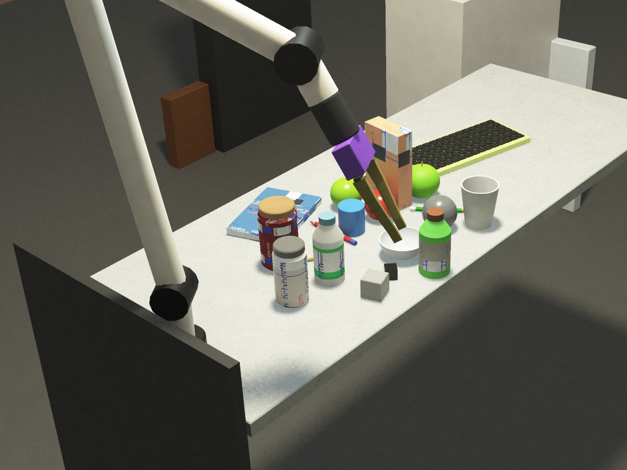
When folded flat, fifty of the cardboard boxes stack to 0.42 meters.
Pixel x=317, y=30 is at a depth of 5.6 meters.
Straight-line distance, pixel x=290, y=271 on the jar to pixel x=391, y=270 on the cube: 0.2 meters.
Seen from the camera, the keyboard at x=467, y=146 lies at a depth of 2.3 meters.
